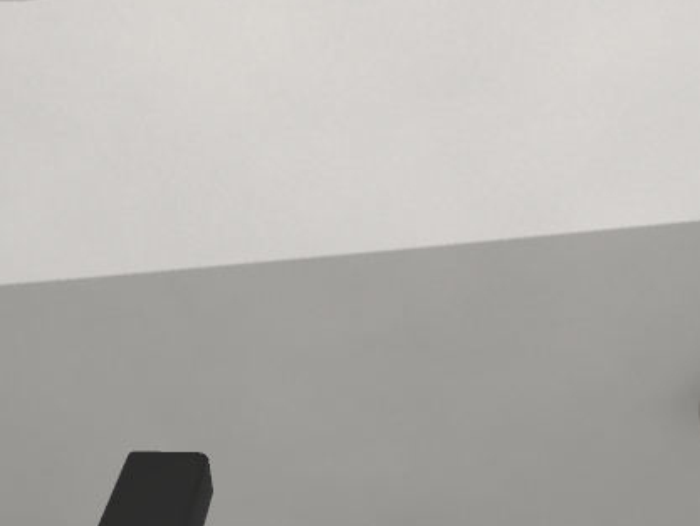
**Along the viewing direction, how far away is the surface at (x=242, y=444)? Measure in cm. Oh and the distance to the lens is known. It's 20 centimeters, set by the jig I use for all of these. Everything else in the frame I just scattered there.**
That's given as 20 cm.

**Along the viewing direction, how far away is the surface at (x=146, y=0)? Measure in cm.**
The depth is 14.2 cm.

